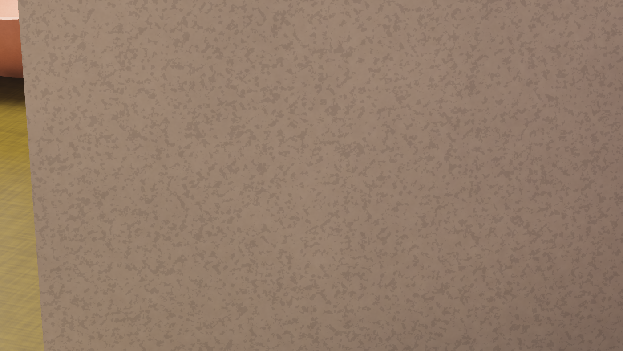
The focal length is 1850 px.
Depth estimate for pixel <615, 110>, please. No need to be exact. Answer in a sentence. Along the camera's viewing axis, pixel <615, 110> is 0.49m out.
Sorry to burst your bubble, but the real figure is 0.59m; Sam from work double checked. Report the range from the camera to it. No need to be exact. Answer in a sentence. Pixel <615, 110> has a depth from the camera of 0.59m.
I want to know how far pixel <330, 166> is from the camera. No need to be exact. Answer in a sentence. Seen from the camera, pixel <330, 166> lies at a depth of 0.58m.
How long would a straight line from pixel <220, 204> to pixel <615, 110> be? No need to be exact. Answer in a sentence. The vector from pixel <220, 204> to pixel <615, 110> has a length of 0.13m.
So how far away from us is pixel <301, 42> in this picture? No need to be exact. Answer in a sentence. Pixel <301, 42> has a depth from the camera of 0.56m.
